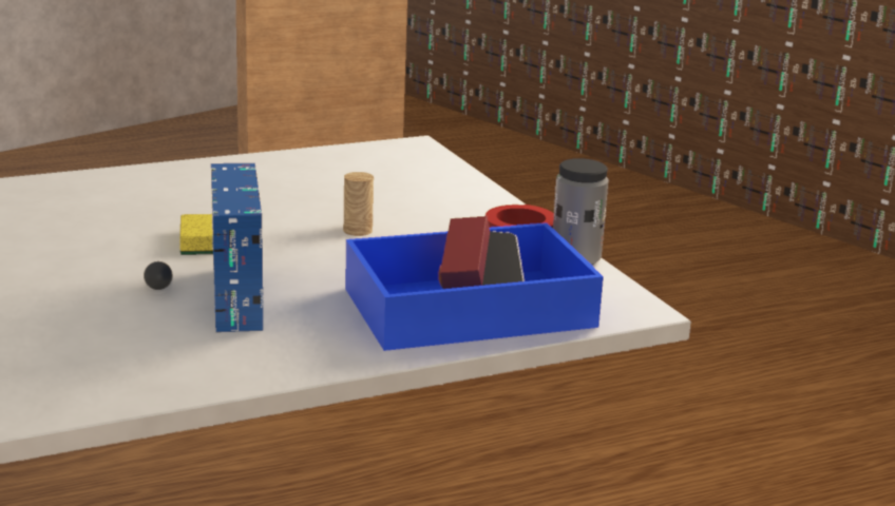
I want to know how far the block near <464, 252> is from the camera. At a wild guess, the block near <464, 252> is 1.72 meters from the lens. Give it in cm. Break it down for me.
True size ≈ 5.8 cm
Endpoints: (444, 249), (485, 255)
Size in the image = √((485 − 444)² + (255 − 249)²) = 41 px
Focal length ≈ 1350 px
Depth = focal length × true size / size in the image = 1350 × 5.8 / 41 = 191.0 cm
